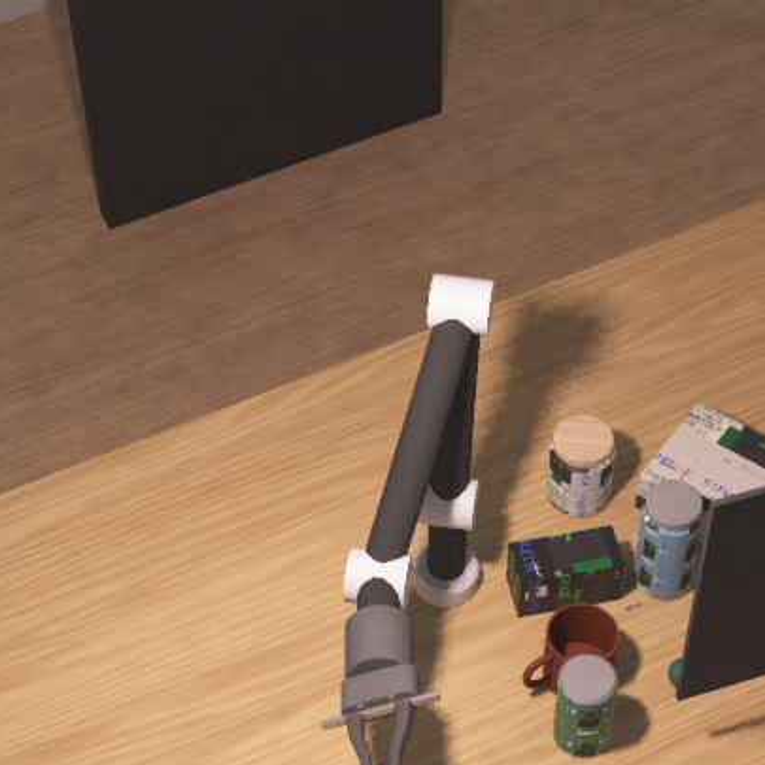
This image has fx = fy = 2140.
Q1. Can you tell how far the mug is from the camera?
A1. 8.3 feet

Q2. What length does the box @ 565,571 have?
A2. 0.4 feet

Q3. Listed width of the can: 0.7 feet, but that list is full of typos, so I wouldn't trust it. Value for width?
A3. 0.2 feet

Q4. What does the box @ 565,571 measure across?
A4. 0.3 feet

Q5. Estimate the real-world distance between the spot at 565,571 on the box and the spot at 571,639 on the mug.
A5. 0.3 feet

